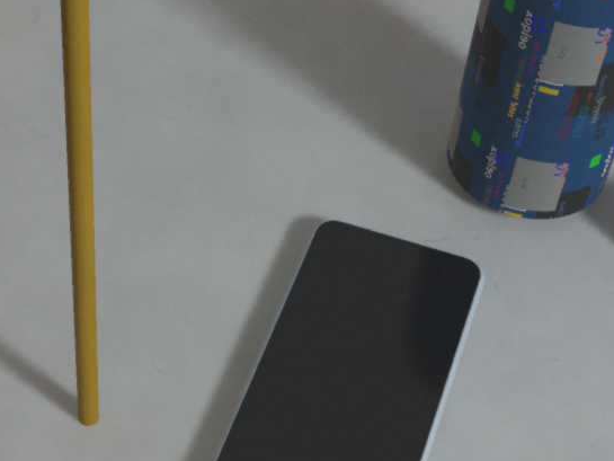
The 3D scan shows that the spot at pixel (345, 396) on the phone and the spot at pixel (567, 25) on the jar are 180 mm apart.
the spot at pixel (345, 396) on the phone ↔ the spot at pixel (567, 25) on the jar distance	180 mm
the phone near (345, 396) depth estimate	639 mm
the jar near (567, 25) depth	638 mm
